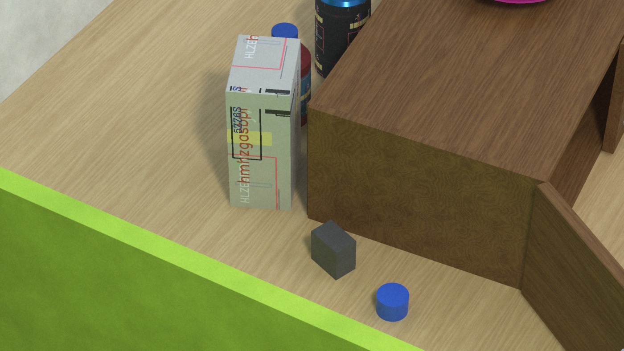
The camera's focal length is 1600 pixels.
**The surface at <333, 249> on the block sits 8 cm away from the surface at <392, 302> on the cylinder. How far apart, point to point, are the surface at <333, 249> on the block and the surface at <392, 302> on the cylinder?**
8 cm.

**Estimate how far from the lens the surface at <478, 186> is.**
153 cm.

